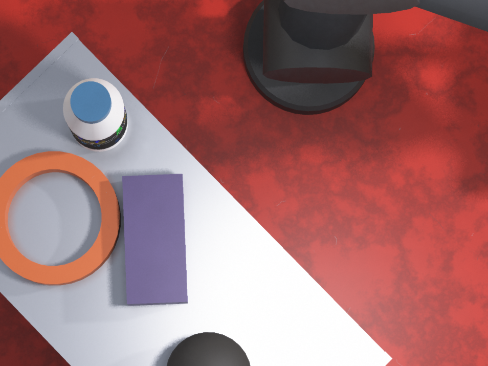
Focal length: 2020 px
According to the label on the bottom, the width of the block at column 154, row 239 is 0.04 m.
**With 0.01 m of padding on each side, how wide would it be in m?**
0.06 m.

